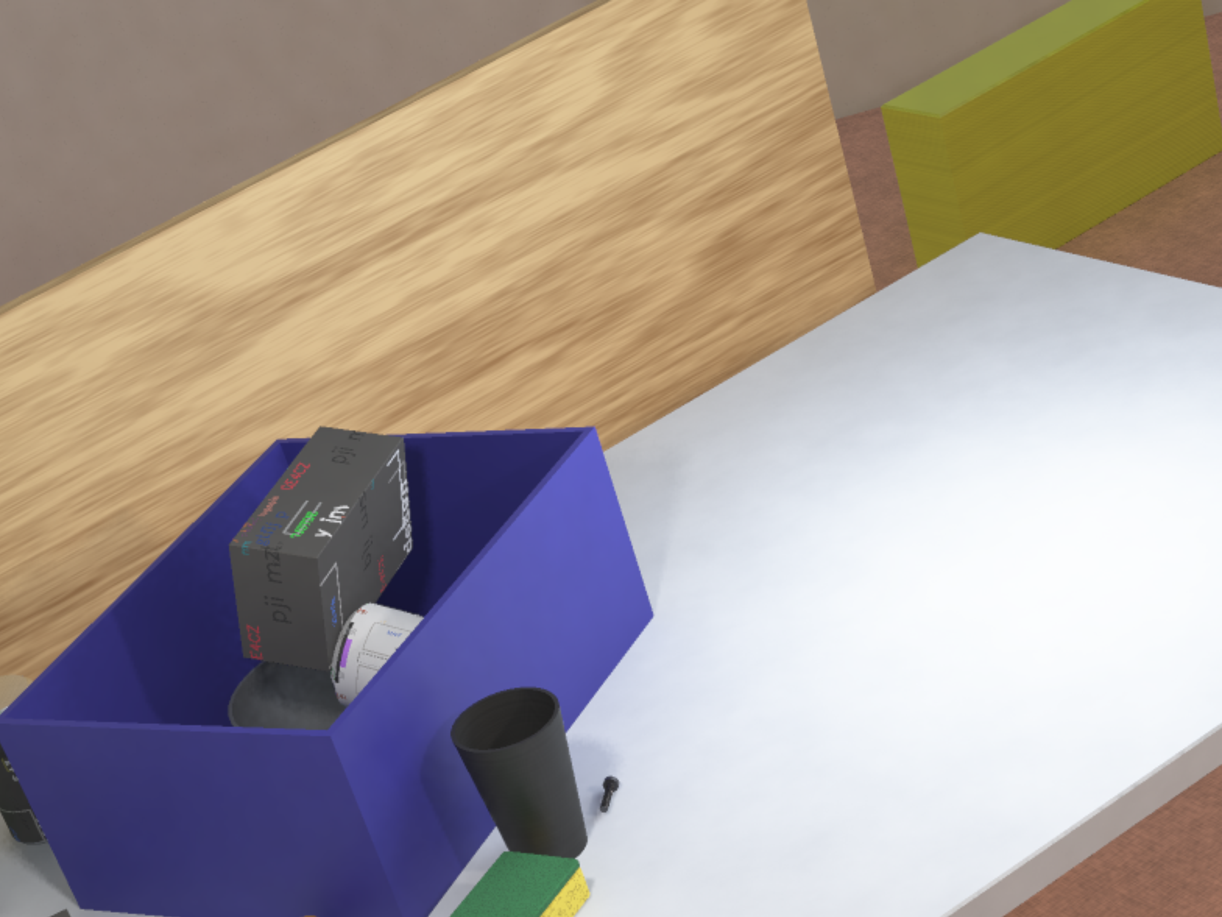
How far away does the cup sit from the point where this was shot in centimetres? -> 174 cm.
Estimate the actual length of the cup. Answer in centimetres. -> 12 cm.
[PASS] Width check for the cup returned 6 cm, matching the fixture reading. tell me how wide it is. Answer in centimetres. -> 6 cm.
